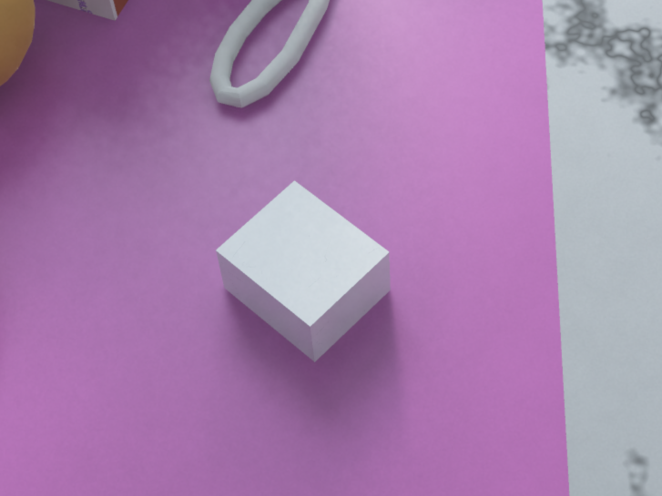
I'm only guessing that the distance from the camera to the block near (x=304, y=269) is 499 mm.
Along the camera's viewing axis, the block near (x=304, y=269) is 417 mm out.
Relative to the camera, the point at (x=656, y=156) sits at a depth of 457 mm.
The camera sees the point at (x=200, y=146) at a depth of 470 mm.
